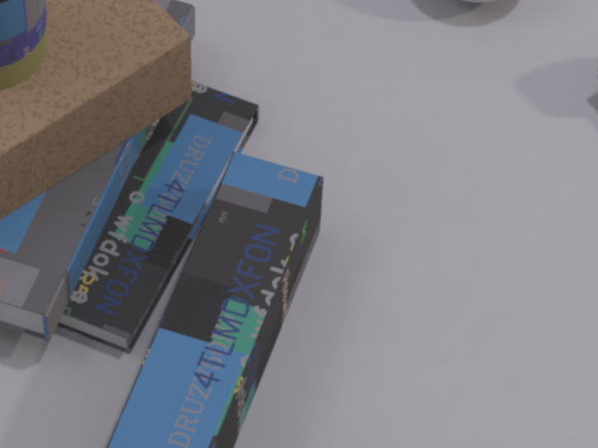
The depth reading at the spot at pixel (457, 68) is 113.5 cm.
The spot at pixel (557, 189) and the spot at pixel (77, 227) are 21.1 cm apart.
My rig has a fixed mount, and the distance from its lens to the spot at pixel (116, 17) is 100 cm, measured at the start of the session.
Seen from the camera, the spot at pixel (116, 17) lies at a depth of 100 cm.
